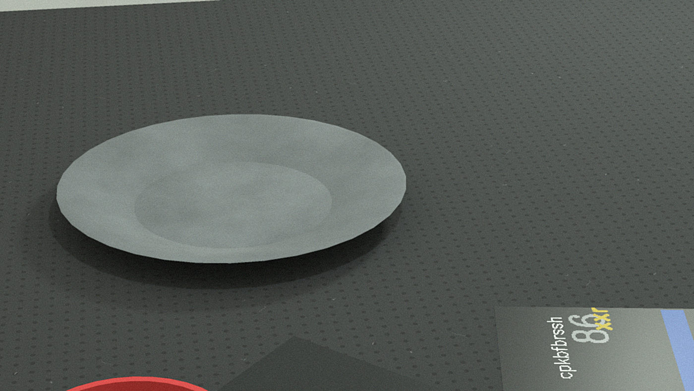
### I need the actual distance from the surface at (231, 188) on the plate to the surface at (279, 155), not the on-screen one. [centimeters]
~5.3 cm.

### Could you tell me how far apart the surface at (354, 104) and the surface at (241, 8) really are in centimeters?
~23.5 cm.

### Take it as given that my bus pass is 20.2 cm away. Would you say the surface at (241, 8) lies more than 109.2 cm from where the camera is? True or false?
True.

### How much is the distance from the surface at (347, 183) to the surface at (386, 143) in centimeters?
~8.7 cm.

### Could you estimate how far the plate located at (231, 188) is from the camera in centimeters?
~95.9 cm.

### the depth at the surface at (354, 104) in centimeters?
~109.5 cm.

